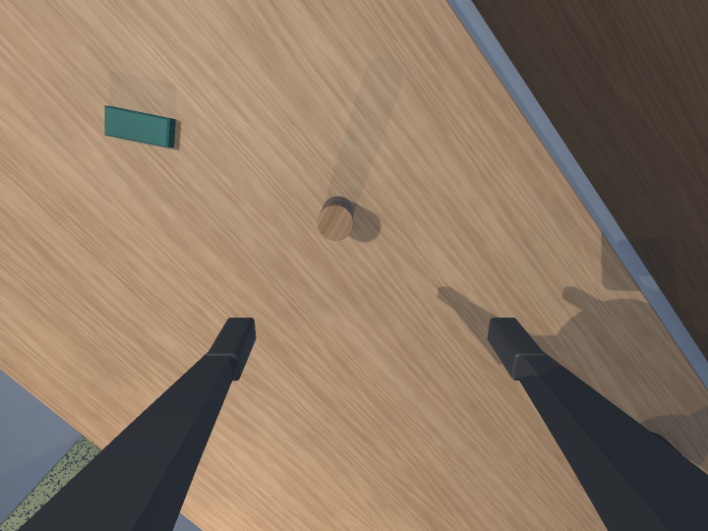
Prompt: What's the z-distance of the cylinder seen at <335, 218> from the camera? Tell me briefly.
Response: The cylinder seen at <335, 218> sits about 0.296 m away.

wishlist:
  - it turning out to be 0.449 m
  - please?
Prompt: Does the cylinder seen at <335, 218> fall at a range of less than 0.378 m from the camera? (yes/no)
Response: Yes

